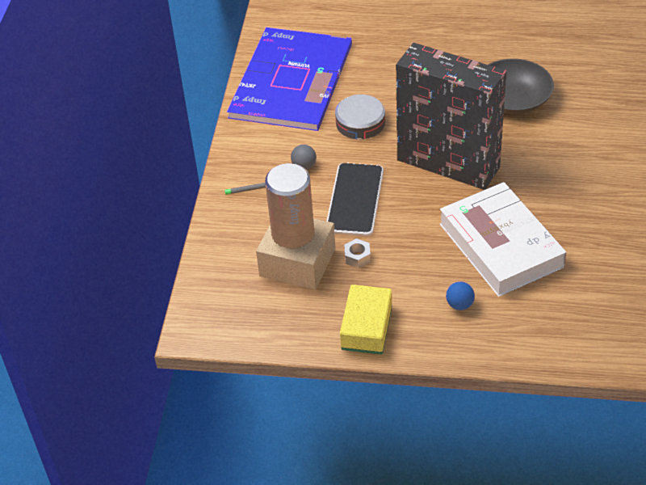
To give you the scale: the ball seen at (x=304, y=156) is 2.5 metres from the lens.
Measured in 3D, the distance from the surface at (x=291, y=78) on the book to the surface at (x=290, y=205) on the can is 0.56 metres.
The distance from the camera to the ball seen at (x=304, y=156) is 2.5 metres.
